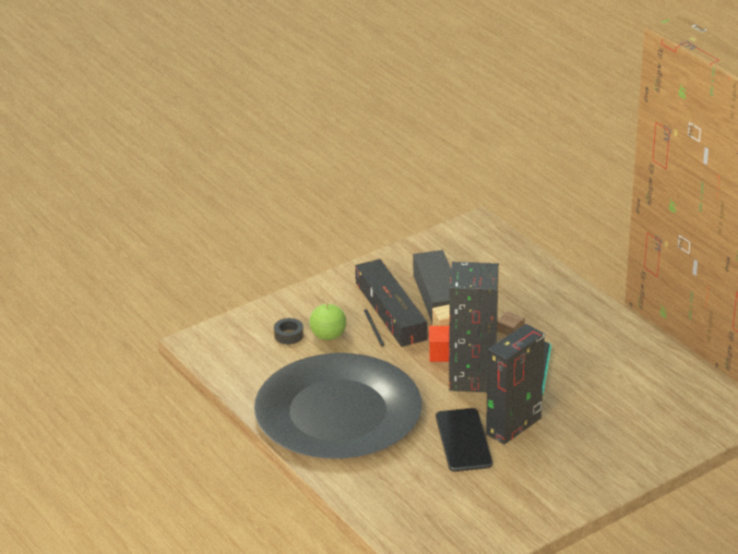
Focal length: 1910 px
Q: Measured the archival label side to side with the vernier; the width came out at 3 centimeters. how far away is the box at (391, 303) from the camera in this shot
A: Depth: 322 centimeters.
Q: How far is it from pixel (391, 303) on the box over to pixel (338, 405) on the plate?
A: Straight line: 25 centimeters.
